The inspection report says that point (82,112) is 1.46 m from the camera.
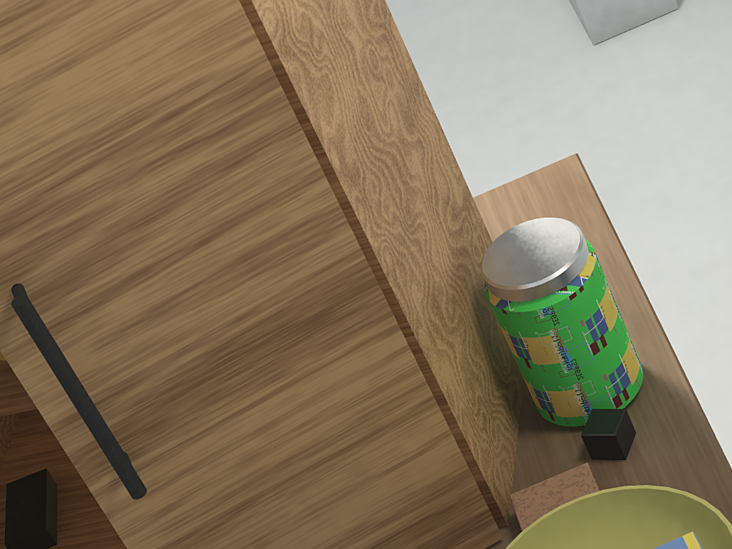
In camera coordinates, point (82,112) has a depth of 1.46 m.
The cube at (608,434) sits 1.77 m from the camera.
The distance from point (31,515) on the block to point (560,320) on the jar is 0.55 m.
